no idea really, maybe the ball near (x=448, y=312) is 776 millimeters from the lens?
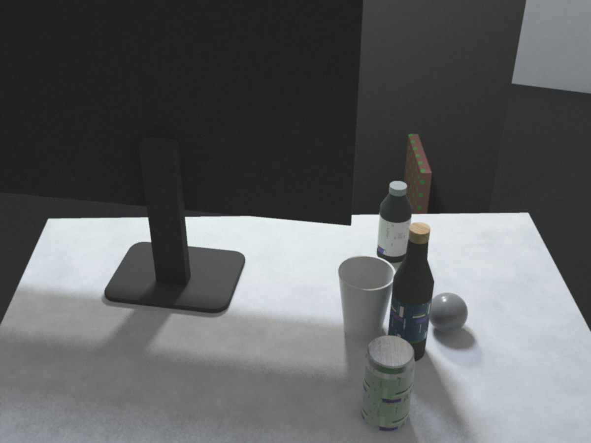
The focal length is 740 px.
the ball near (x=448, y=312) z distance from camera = 1159 millimeters
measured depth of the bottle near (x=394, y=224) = 1305 millimeters
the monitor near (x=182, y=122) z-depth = 1134 millimeters
